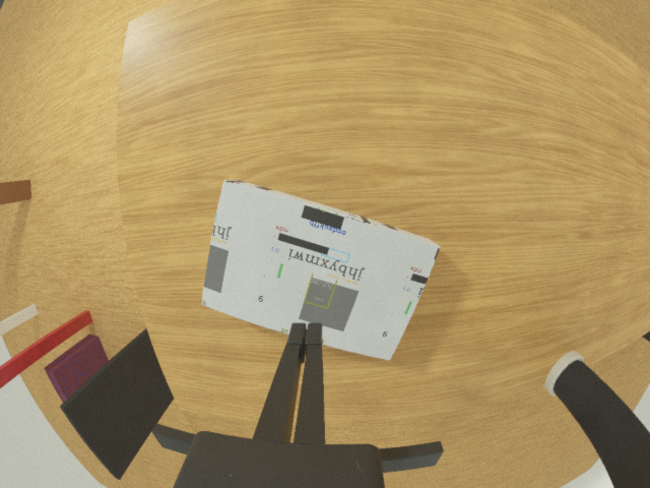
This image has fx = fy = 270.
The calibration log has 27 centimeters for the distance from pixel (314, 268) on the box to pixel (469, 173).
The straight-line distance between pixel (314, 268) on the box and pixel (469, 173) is 27 centimeters.
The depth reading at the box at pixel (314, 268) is 34.2 centimeters.
